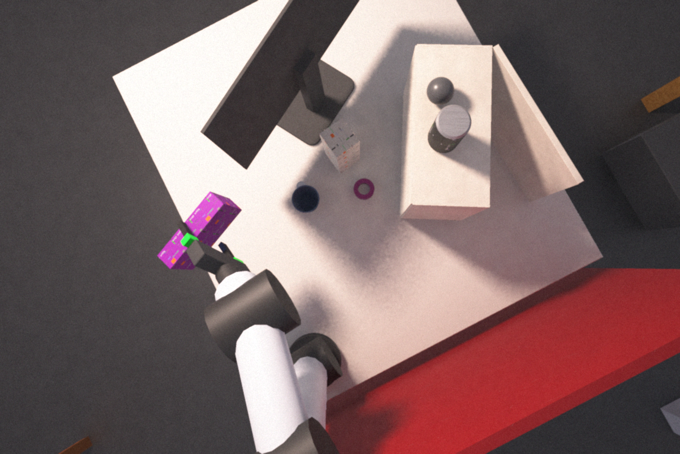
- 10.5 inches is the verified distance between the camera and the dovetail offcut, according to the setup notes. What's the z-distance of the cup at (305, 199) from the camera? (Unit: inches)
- Approx. 51.8 inches.
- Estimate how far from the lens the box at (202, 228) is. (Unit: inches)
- Approx. 37.4 inches.
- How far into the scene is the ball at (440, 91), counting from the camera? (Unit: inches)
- Approx. 38.3 inches.
